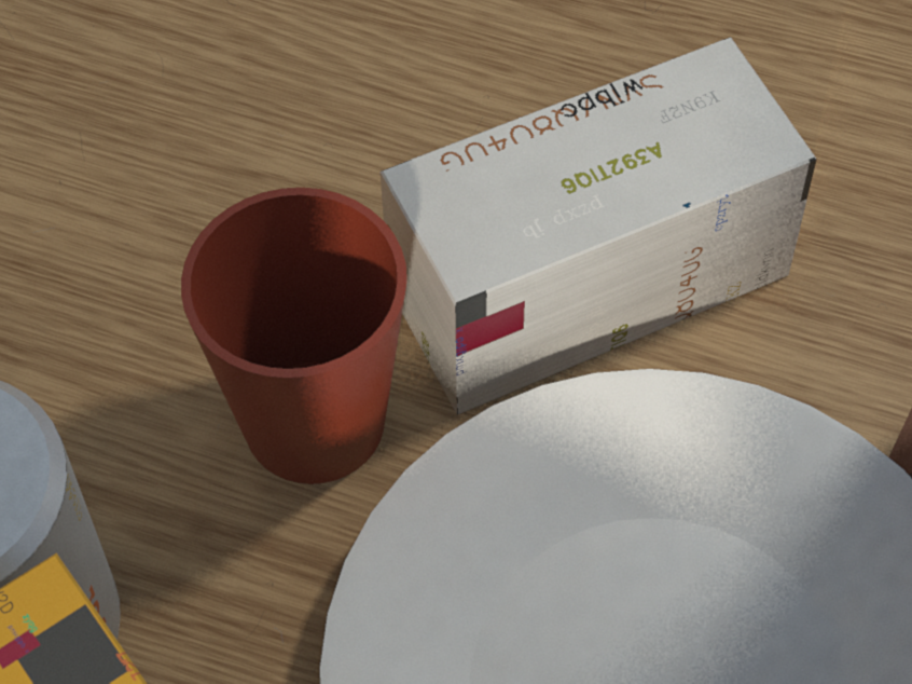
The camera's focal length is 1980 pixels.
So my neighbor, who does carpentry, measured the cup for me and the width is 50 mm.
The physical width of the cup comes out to 50 mm.
